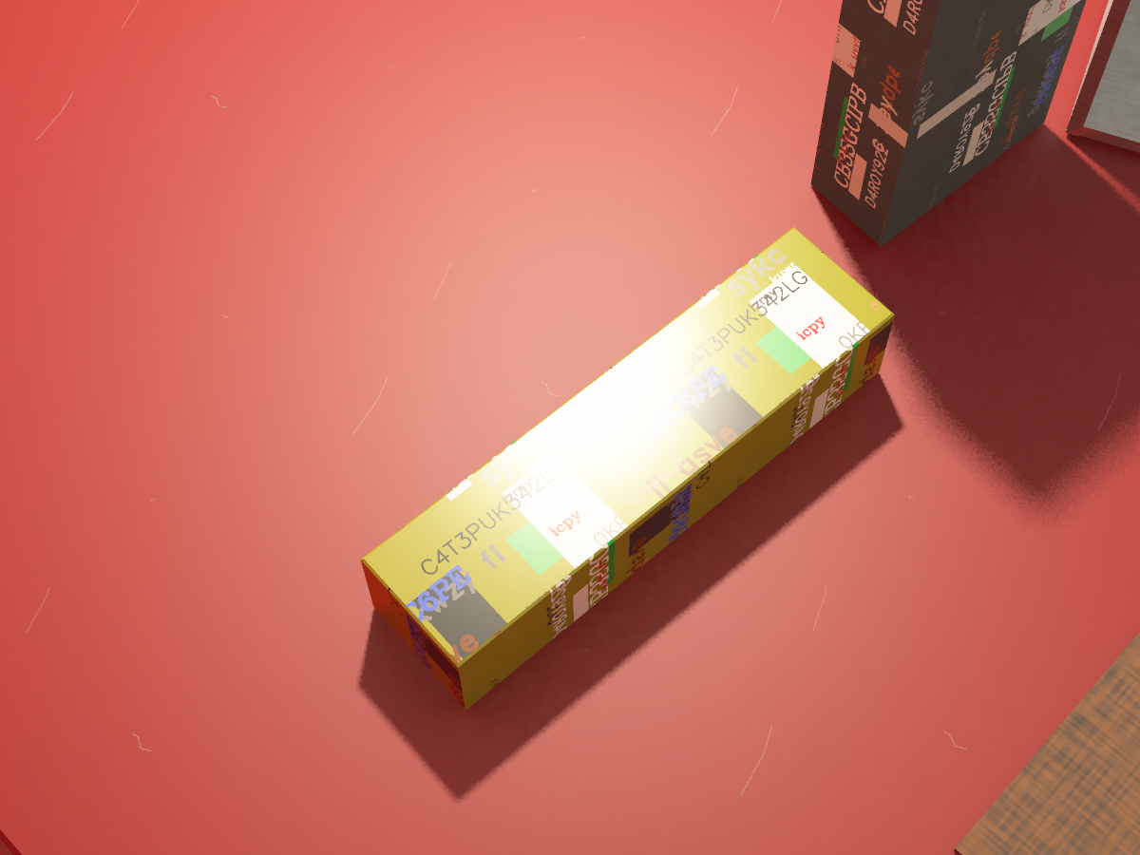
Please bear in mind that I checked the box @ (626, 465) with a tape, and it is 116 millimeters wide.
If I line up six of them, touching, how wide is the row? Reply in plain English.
That would be 696 millimeters.
